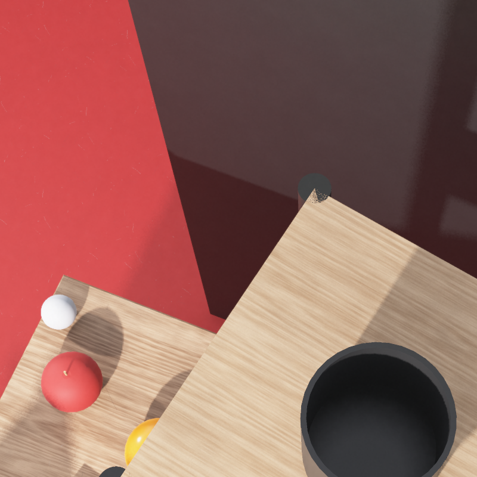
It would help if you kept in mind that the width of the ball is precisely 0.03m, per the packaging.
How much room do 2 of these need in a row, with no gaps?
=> 0.06m.
